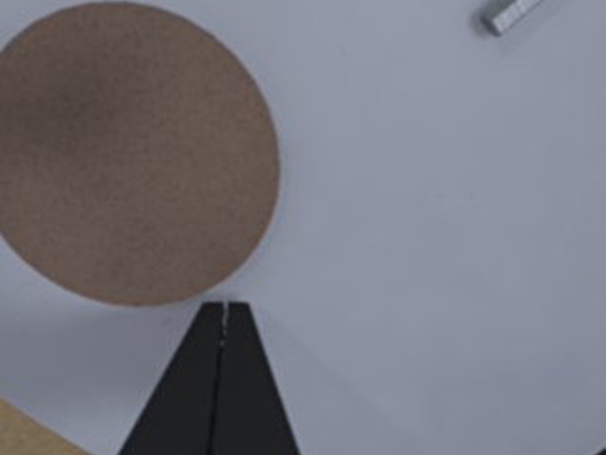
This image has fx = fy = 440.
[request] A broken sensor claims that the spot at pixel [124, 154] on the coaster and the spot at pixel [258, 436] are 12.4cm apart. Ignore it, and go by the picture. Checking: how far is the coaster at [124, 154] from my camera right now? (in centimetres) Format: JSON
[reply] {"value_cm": 11.9}
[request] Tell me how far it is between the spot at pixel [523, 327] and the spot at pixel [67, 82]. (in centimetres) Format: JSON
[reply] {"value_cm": 19.9}
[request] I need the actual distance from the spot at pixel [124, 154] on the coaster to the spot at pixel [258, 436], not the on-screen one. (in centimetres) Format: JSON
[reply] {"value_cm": 8.4}
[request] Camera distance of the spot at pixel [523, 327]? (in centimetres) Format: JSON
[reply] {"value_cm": 17.9}
